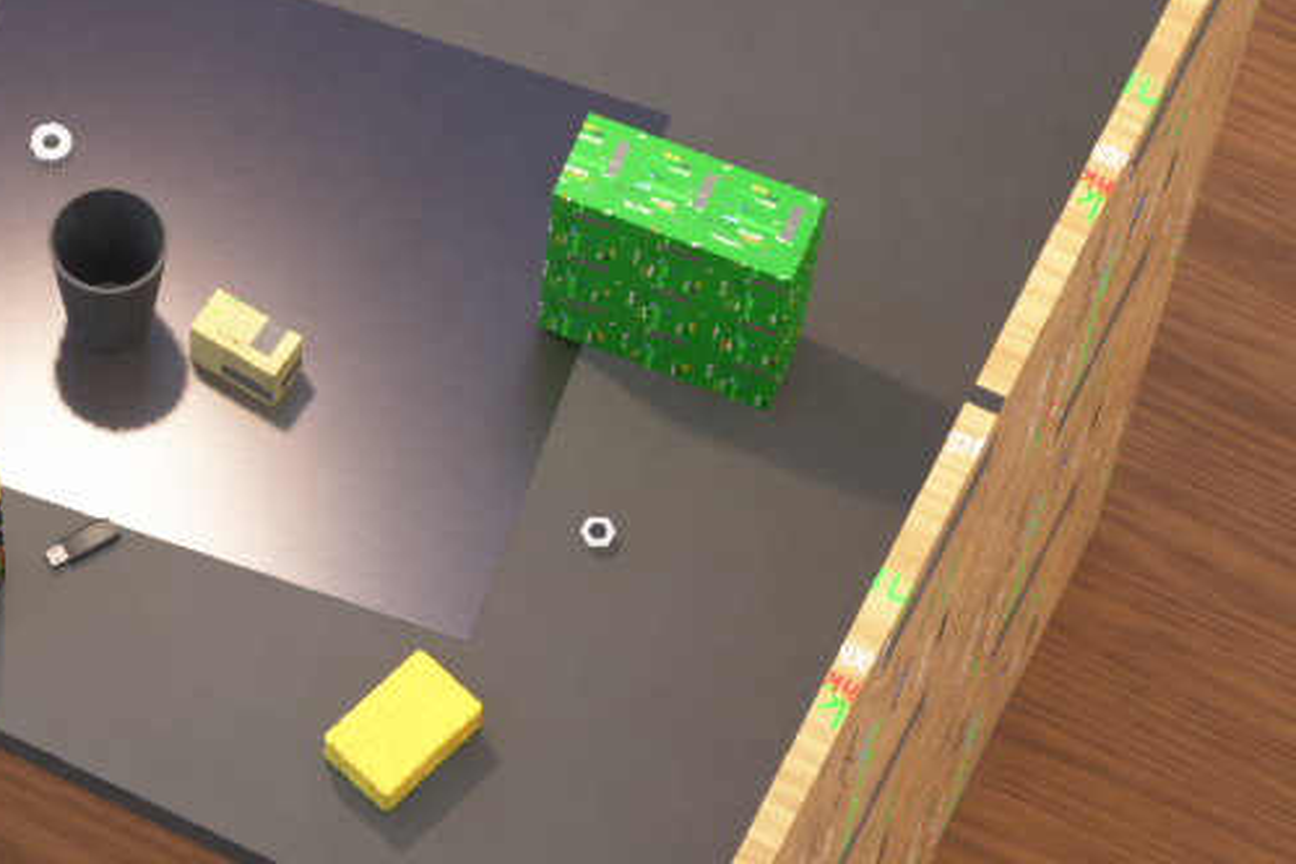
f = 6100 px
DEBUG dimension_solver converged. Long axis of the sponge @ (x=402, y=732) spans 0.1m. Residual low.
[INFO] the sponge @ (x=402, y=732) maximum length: 0.1m.
